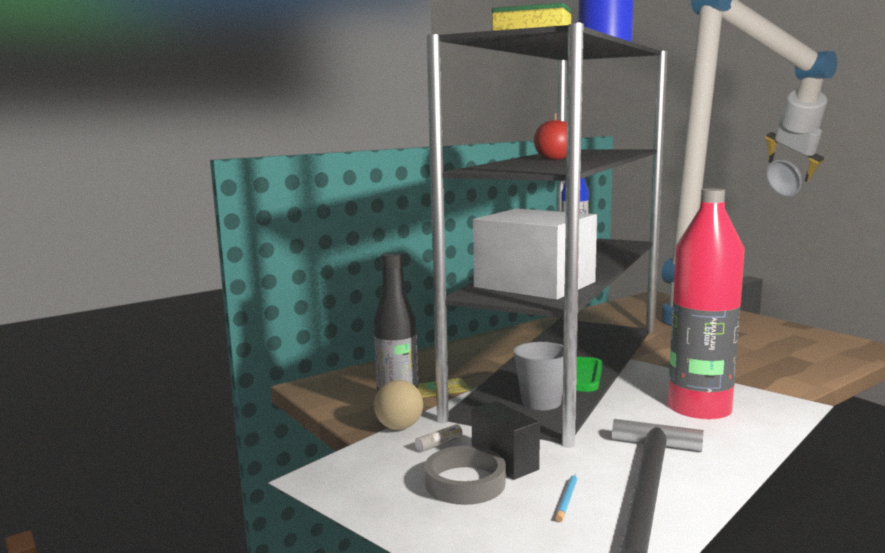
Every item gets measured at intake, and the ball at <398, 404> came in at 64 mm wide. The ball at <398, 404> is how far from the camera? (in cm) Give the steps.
True size ≈ 6.4 cm, as given
Edges: (374, 405), (422, 405)
Size in the image = 422 - 374 = 48 px
Focal length ≈ 720 px
Depth = focal length × true size / size in the image = 720 × 6.4 / 48 = 96.0 cm
